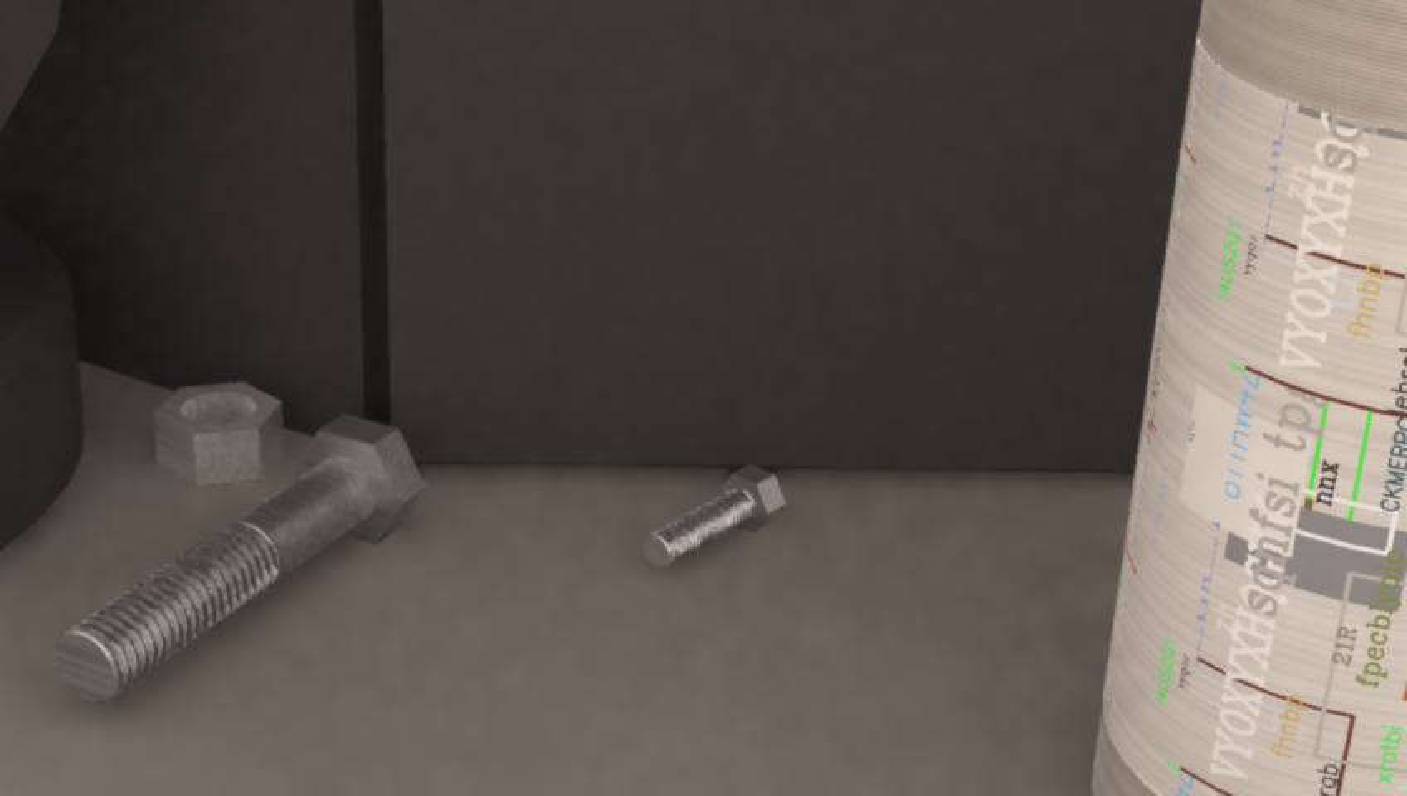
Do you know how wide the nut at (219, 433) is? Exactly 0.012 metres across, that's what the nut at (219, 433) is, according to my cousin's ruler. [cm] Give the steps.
Real span = 1.2 cm (as stated)
There's nothing to calculate: the width is 1.2 cm.
